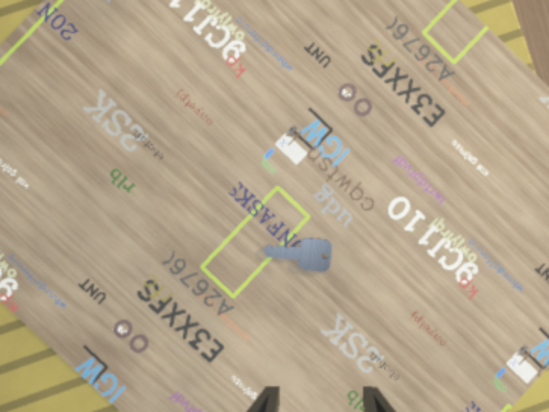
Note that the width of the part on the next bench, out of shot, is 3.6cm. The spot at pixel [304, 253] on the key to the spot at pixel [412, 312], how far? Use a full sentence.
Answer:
Going straight from the spot at pixel [304, 253] on the key to the spot at pixel [412, 312] covers 8.1cm.
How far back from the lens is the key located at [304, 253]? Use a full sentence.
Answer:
In camera coordinates, the key located at [304, 253] has a depth of 40.7cm.
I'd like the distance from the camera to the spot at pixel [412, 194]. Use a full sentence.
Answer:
The range from the camera to the spot at pixel [412, 194] is 40.6cm.
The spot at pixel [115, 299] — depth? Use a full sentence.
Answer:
Seen from the camera, the spot at pixel [115, 299] lies at a depth of 41.5cm.
